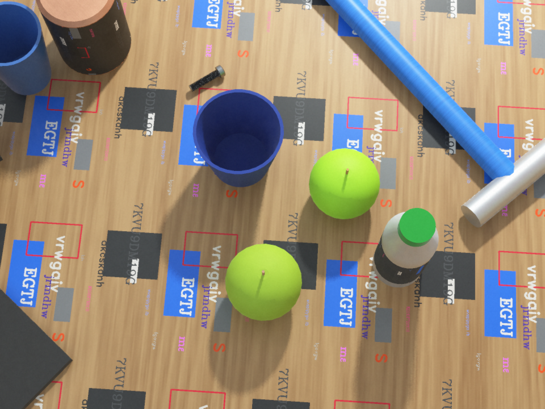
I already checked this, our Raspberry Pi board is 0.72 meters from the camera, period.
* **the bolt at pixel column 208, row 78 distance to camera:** 0.96 meters
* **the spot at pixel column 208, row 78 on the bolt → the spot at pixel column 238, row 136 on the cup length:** 0.07 meters
